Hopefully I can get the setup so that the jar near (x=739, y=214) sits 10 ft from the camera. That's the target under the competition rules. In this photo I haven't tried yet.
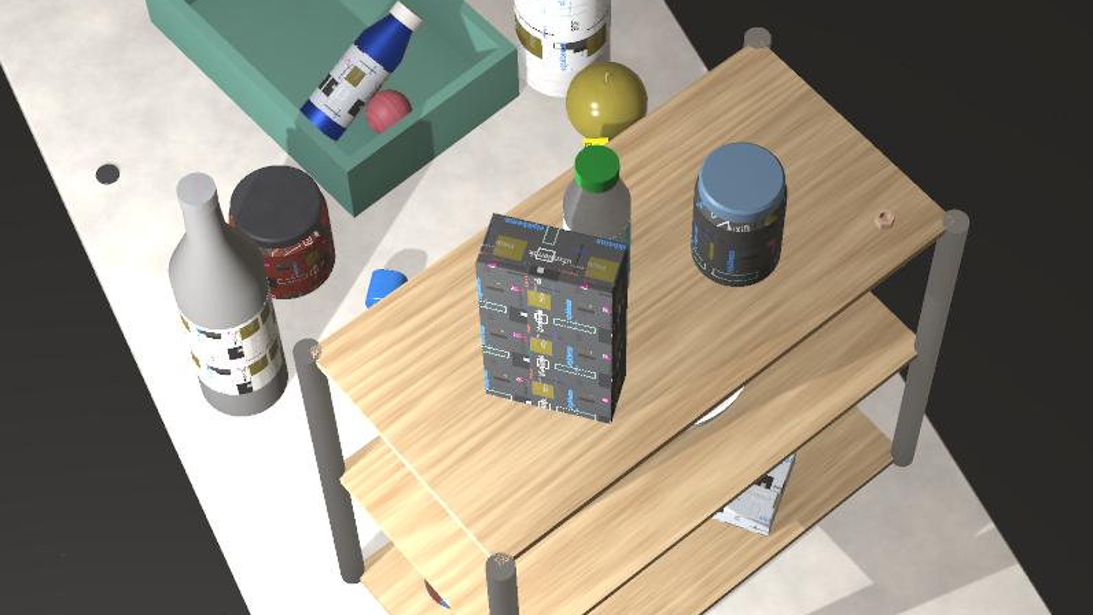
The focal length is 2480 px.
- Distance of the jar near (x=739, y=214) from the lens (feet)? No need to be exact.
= 6
